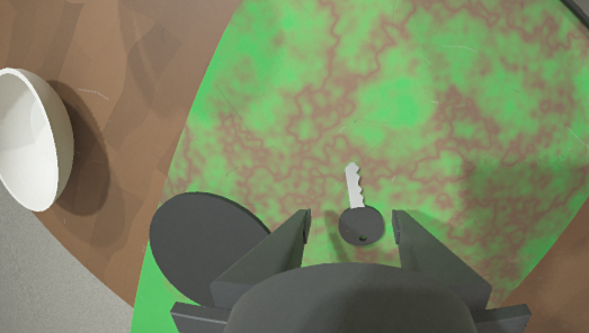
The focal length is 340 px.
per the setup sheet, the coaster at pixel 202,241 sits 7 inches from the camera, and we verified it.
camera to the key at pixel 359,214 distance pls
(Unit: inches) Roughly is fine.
Roughly 6 inches.
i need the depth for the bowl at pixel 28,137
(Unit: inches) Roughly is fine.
Roughly 7 inches.
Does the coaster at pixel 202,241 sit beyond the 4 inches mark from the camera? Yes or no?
Yes.
